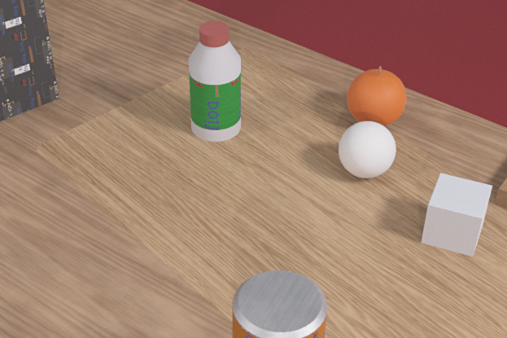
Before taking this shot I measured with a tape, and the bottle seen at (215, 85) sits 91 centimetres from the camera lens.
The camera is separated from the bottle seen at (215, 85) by 91 centimetres.
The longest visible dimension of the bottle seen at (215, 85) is 13 centimetres.
